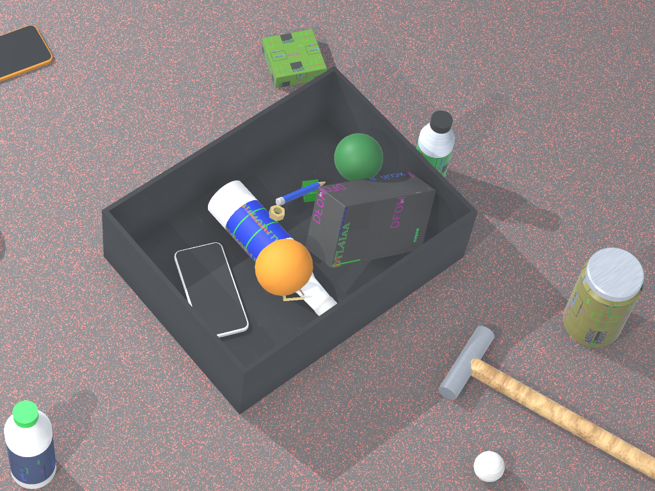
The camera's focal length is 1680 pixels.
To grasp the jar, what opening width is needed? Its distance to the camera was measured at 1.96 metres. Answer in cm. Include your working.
Depth = 196.0 cm (your figure)
Opposite edges: (576, 283), (631, 311)
Apparent span = √((631 − 576)² + (311 − 283)²) = 62 px
Physical span = depth × apparent span ÷ focal length = 196.0 × 62 ÷ 1680 = 7.2 cm
